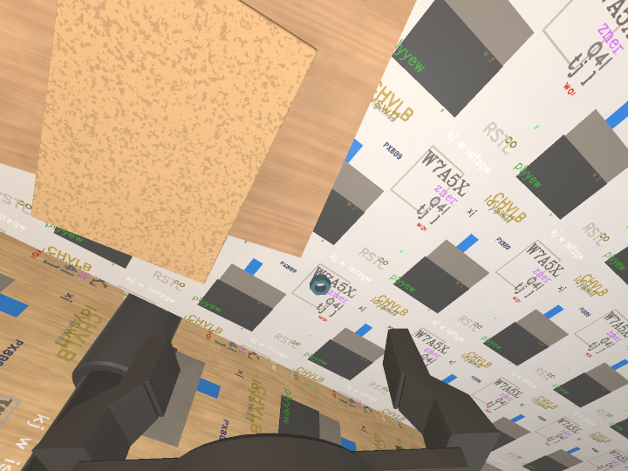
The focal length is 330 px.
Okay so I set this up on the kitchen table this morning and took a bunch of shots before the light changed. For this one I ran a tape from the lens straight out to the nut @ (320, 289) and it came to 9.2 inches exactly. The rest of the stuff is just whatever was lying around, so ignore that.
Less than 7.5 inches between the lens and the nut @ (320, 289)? no
